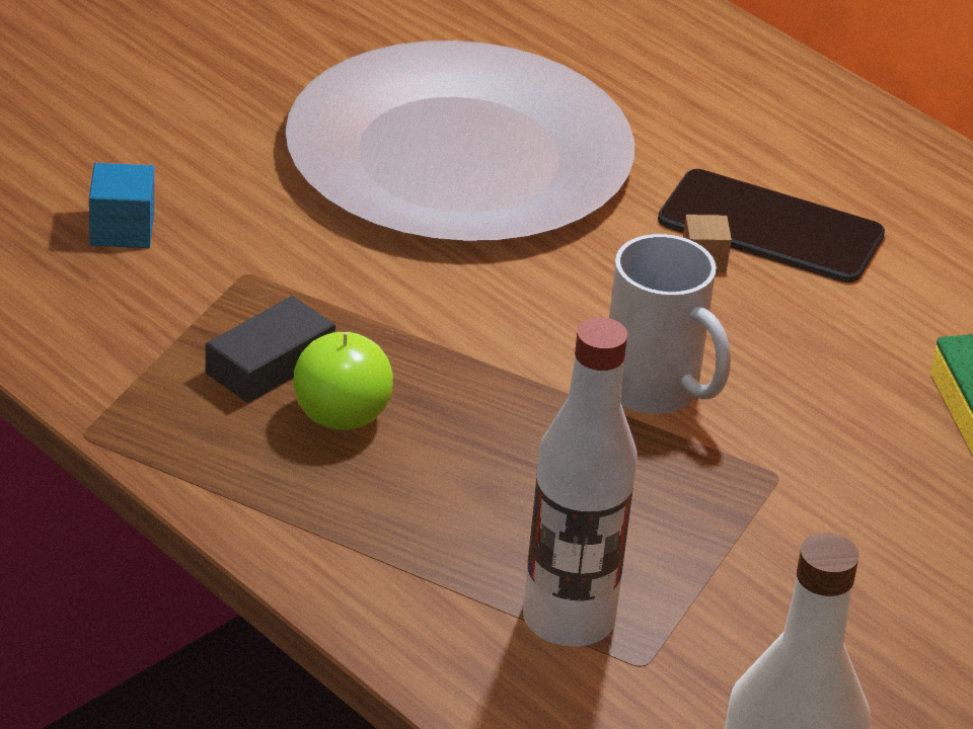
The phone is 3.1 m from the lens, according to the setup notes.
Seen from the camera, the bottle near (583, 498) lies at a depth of 2.52 m.
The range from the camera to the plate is 3.21 m.
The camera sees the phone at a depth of 3.1 m.
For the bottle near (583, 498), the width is 0.08 m.
